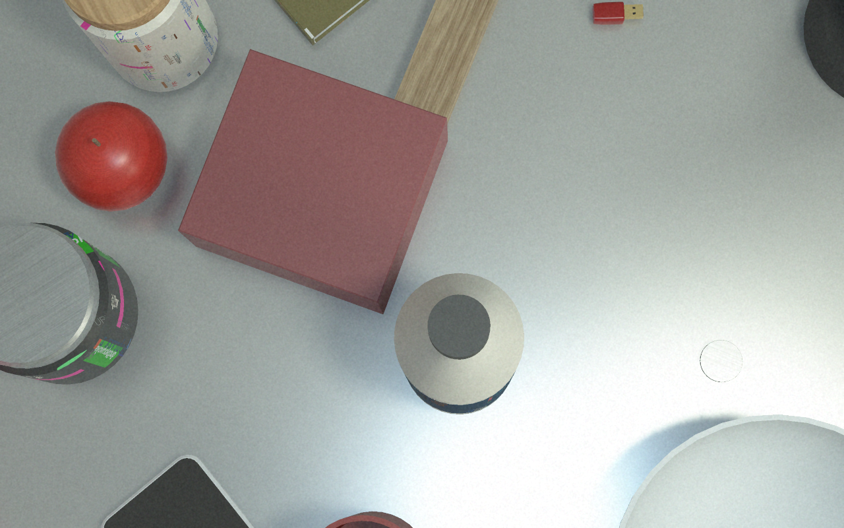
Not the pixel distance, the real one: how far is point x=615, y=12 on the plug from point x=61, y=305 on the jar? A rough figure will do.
approximately 0.38 metres
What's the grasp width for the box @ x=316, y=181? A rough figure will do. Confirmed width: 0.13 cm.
Roughly 0.13 metres. The 0.13 cm figure must have the wrong number or unit.
